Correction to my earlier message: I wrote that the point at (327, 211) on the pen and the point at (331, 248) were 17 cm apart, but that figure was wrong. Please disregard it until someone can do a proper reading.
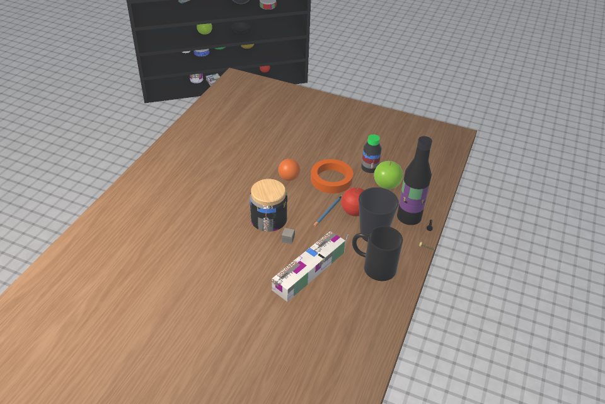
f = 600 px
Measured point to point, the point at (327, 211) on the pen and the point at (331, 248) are 15 cm apart.
